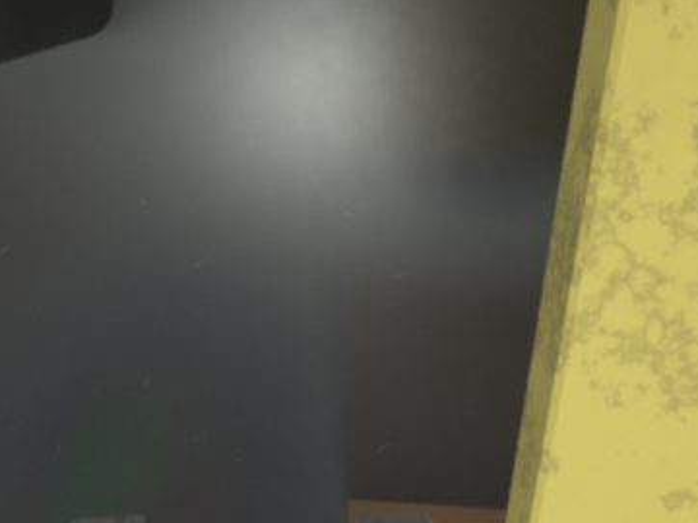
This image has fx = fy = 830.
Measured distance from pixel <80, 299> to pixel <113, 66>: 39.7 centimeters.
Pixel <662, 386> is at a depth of 28.3 centimeters.
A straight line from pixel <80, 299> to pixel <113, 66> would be 39.7 centimeters long.
